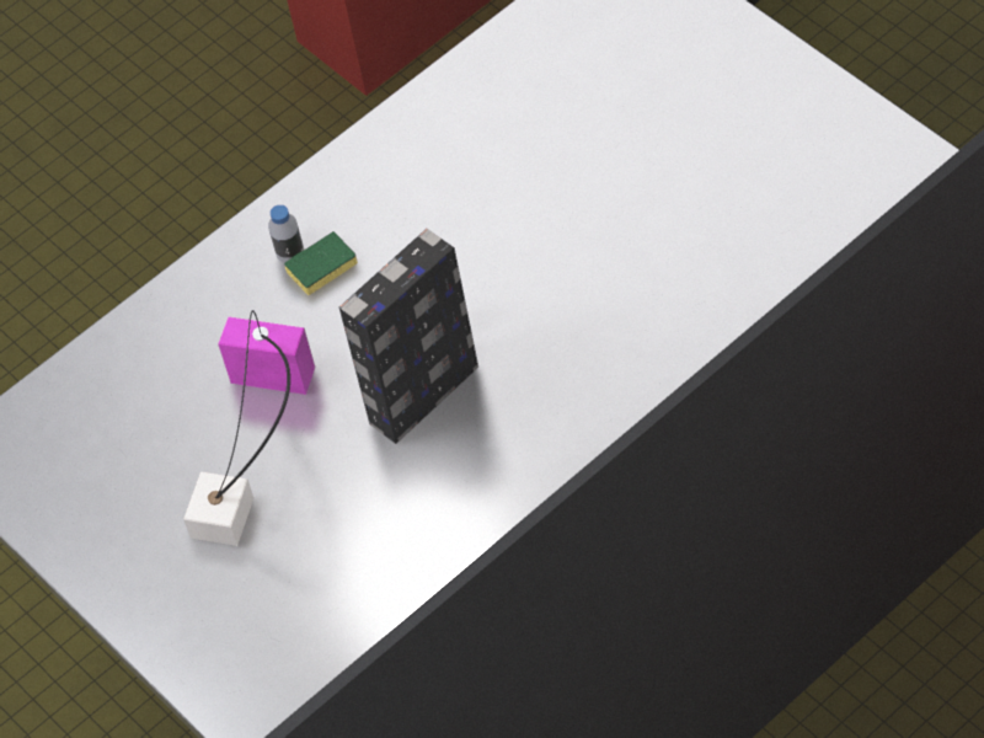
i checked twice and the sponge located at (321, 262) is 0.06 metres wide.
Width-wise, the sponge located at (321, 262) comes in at 0.06 metres.
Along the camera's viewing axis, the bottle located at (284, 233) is 4.28 metres out.
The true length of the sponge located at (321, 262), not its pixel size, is 0.09 metres.
